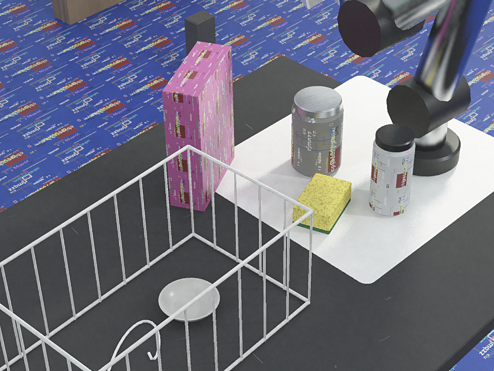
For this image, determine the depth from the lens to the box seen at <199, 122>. Roughly 1.58 m
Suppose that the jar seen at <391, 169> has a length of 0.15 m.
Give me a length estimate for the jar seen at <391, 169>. 0.15 m
